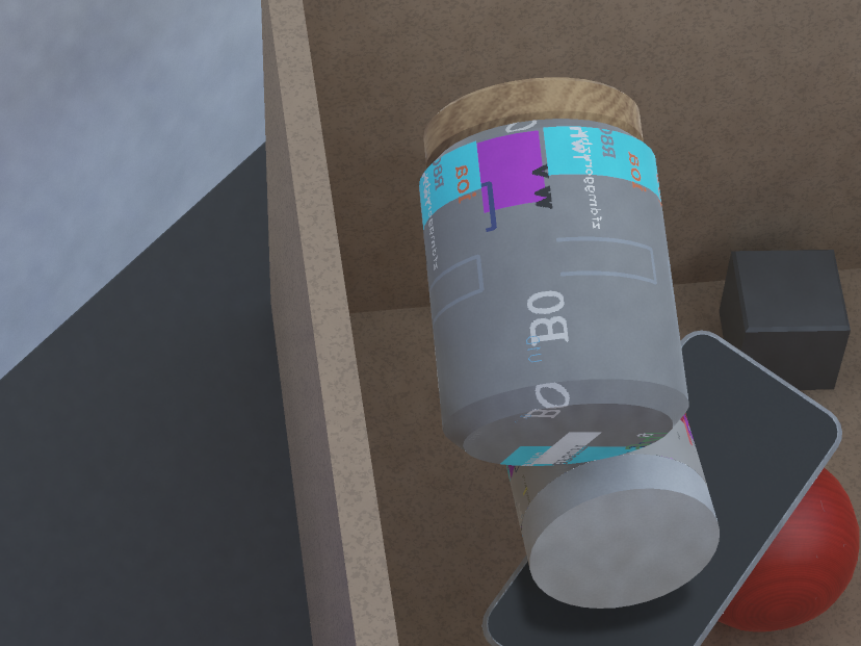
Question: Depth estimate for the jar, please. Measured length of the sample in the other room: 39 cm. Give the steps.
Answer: Real size ≈ 12.9 cm
Edges: (523, 80), (571, 463)
Size in the image = √((571 − 523)² + (463 − 80)²) = 386 px
Focal length ≈ 2320 px
Distance from the camera = focal length × real size / size in the image = 2320 × 12.9 / 386 = 77.5 cm
